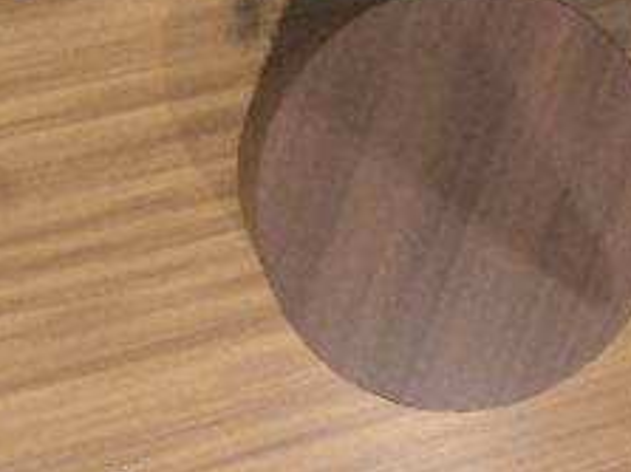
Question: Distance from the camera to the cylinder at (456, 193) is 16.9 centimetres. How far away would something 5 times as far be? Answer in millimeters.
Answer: 845

